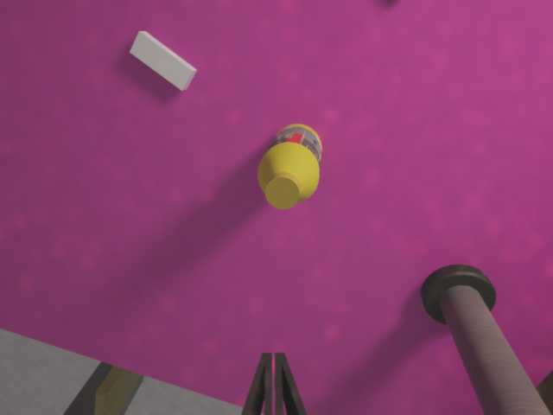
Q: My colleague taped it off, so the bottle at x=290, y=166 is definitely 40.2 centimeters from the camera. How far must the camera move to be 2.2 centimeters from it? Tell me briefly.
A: Going by the figure you gave, it's 38 centimeters.
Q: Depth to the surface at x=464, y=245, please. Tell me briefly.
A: The camera is 57.4 centimeters from the surface at x=464, y=245.
